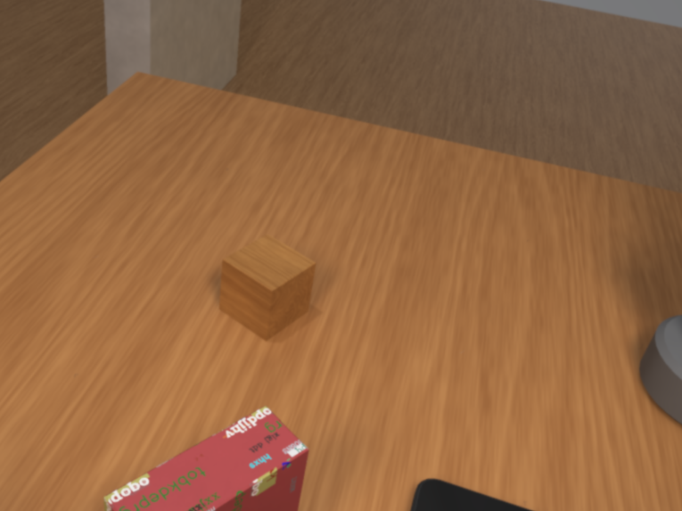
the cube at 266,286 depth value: 445 mm
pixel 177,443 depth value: 395 mm
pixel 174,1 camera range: 2068 mm
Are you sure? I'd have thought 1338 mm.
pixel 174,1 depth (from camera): 2068 mm
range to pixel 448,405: 447 mm
